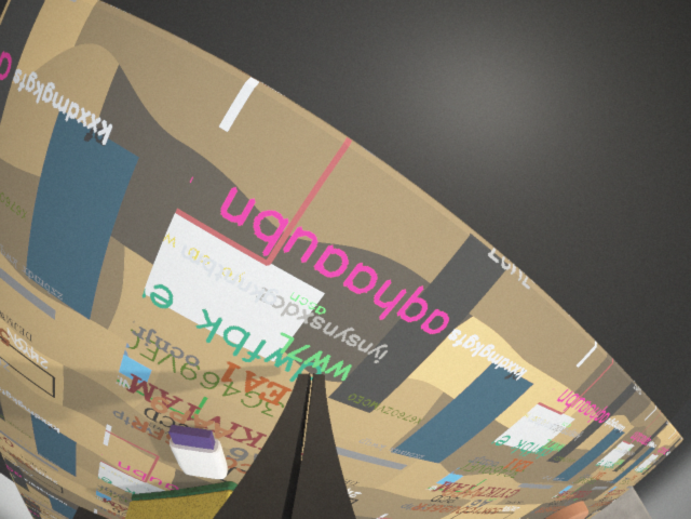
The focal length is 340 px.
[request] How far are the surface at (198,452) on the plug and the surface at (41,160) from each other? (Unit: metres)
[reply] 0.144
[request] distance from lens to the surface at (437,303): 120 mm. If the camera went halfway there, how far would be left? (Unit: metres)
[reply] 0.06
